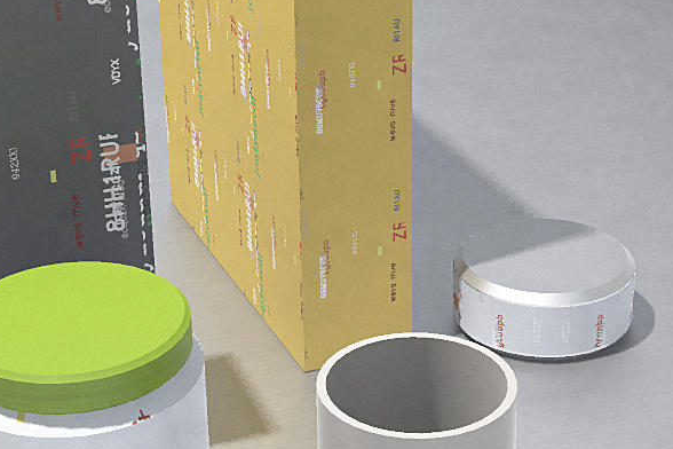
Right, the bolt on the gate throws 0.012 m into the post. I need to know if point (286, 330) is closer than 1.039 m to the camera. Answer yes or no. yes
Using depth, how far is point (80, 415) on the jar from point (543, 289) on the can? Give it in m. roughly 0.294 m
